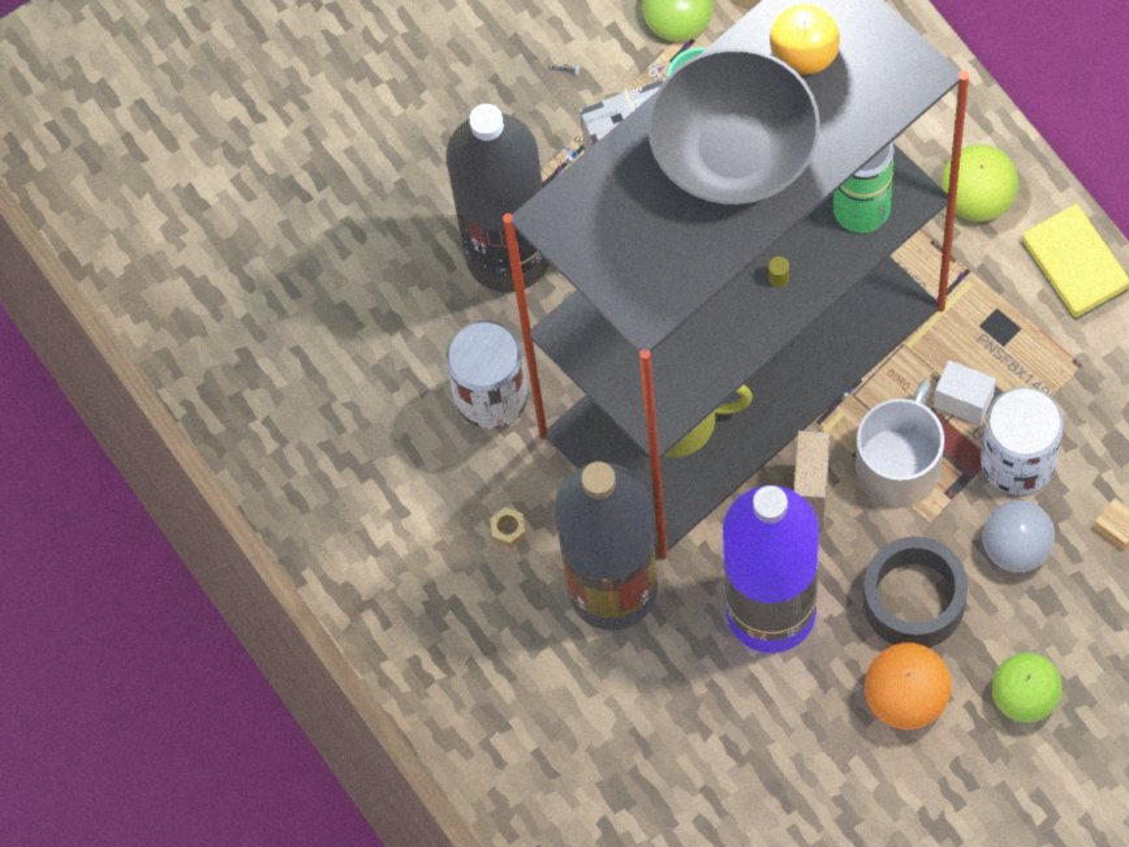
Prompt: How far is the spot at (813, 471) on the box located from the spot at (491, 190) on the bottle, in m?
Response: 0.41 m

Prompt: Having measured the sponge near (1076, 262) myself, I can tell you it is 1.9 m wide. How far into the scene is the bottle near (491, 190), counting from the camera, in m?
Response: 3.65 m

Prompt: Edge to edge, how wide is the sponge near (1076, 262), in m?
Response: That 1.9 m doesn't fit this picture. I'd estimate 0.07 m.

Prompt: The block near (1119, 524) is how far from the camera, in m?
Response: 3.75 m

